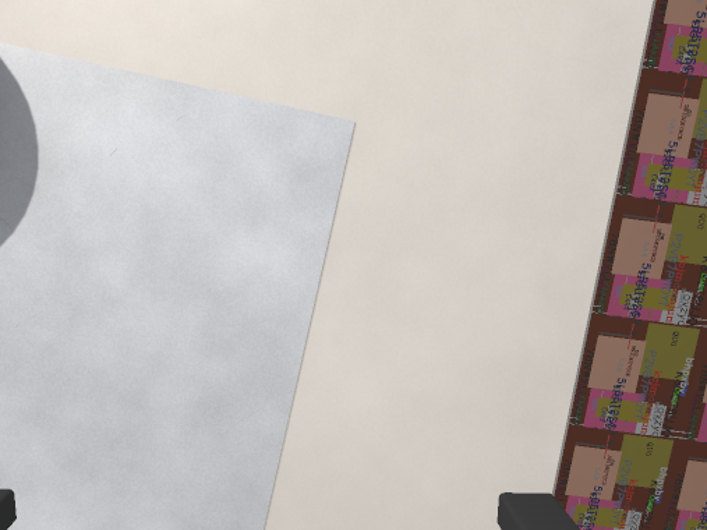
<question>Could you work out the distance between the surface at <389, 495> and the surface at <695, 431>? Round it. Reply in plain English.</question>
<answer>approx 1.14 m</answer>
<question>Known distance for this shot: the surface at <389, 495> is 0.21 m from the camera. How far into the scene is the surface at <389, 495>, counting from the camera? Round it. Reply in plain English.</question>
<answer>It's 0.21 m away.</answer>
